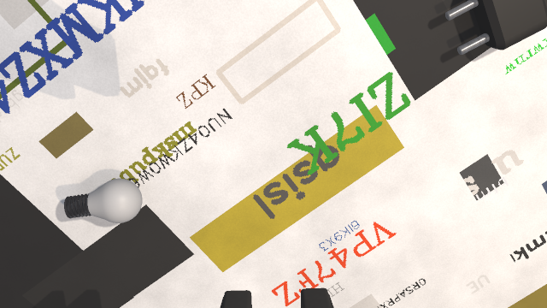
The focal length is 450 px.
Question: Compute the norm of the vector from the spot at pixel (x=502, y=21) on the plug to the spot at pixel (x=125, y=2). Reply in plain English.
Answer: In the real scene, the spot at pixel (x=502, y=21) on the plug and the spot at pixel (x=125, y=2) are separated by 18 centimeters, point to point.

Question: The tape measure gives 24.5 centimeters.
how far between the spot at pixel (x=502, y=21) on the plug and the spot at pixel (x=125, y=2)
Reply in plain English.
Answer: The 3D distance between the spot at pixel (x=502, y=21) on the plug and the spot at pixel (x=125, y=2) comes to 24.5 centimeters.

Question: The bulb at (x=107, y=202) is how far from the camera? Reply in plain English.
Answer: Along the camera's viewing axis, the bulb at (x=107, y=202) is 30.7 centimeters out.

